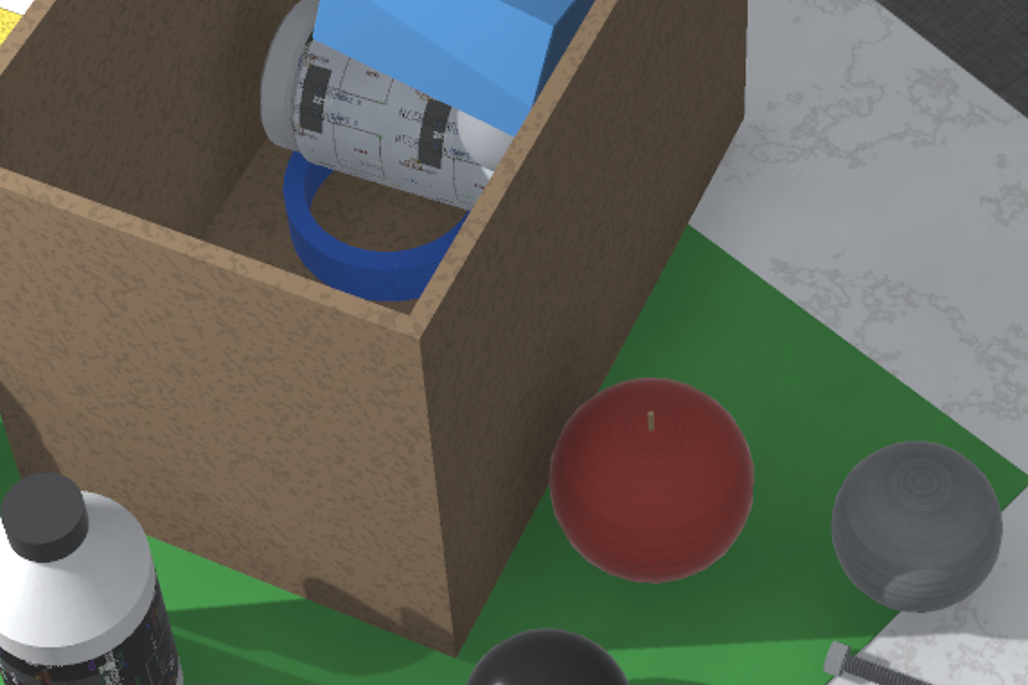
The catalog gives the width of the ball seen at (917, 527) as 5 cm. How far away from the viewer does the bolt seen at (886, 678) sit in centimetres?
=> 88
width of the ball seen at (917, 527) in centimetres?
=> 5
